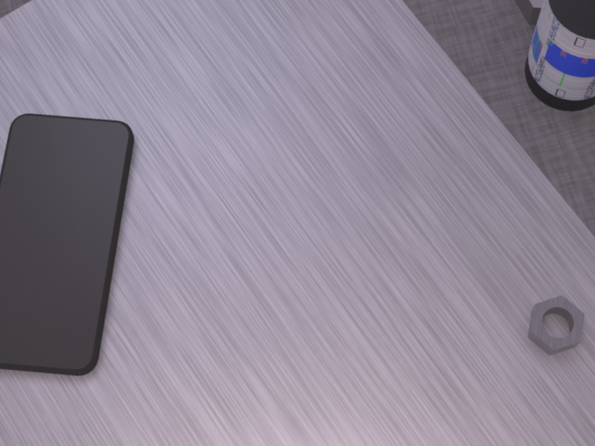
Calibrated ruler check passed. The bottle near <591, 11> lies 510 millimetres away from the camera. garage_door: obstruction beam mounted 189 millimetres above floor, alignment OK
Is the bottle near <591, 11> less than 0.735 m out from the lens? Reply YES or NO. YES
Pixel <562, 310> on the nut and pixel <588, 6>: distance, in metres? 0.143
